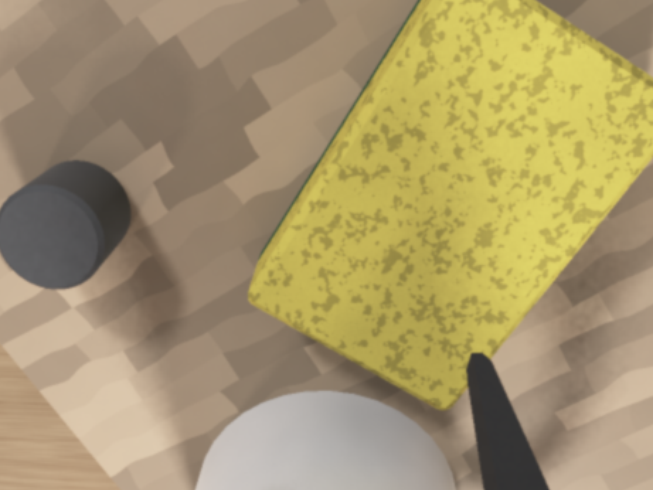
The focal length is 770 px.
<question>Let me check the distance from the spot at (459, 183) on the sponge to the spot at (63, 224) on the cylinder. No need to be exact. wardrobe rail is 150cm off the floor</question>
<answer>approx. 10cm</answer>
